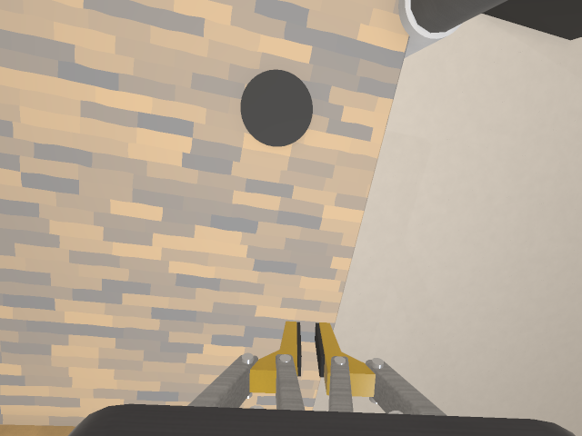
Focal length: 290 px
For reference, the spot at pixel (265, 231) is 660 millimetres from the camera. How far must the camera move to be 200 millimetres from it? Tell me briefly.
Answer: That comes to 460 millimetres.
